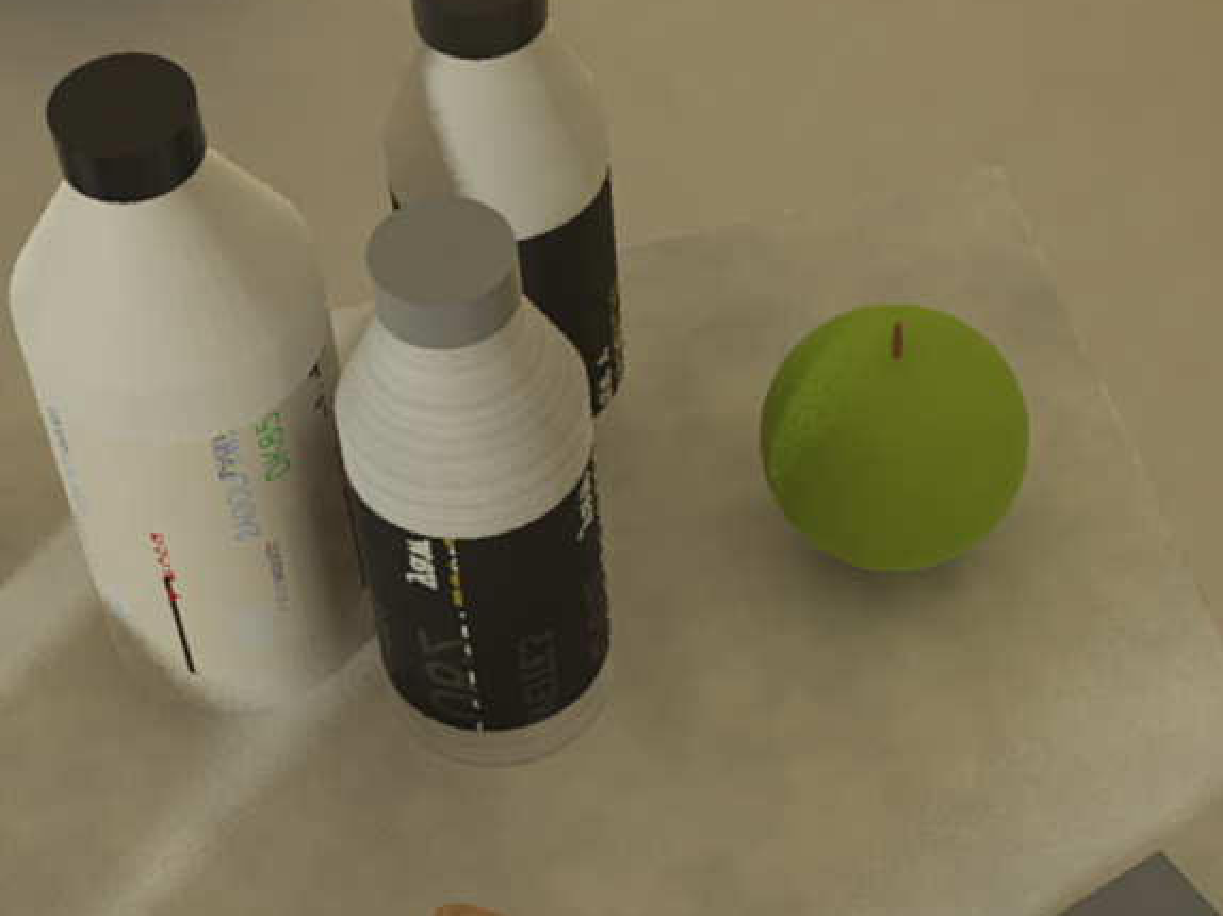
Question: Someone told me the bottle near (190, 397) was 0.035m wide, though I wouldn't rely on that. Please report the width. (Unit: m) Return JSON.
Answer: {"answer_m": 0.064}

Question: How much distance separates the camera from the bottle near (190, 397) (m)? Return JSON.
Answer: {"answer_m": 0.602}

